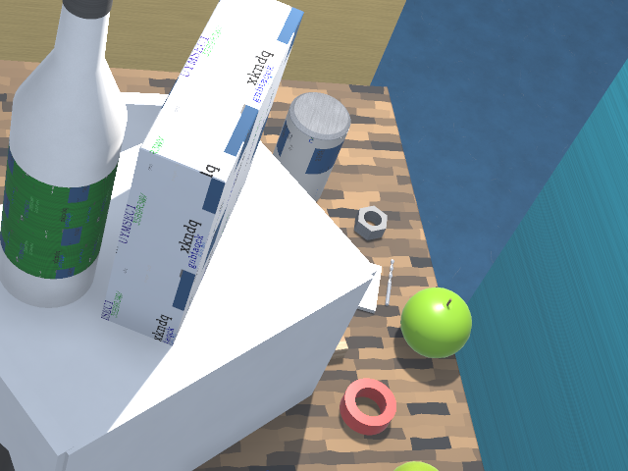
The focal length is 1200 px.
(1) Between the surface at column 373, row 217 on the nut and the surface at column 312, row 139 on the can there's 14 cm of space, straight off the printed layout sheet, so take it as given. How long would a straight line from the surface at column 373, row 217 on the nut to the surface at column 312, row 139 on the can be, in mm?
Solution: 140 mm
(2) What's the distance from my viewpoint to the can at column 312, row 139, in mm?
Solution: About 1186 mm
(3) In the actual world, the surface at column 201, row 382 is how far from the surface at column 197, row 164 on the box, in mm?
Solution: About 214 mm
